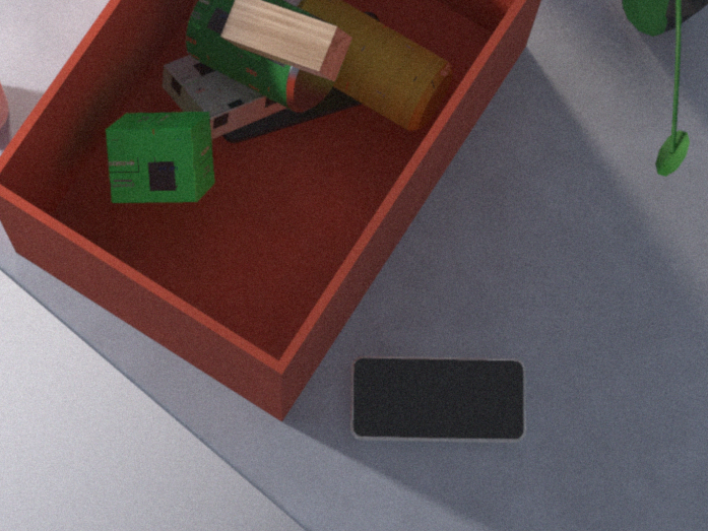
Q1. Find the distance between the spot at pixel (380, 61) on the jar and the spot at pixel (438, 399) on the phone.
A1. Roughly 0.28 metres.

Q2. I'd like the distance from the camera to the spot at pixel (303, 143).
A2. It's 1.86 metres away.

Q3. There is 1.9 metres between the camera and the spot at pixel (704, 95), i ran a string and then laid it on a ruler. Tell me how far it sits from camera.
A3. 1.9 metres.

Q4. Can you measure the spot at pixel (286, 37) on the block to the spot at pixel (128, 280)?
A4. I get 0.22 metres.

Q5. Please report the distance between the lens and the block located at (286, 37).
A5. It's 1.69 metres away.

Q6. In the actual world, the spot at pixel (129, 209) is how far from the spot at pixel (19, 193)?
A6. 0.15 metres

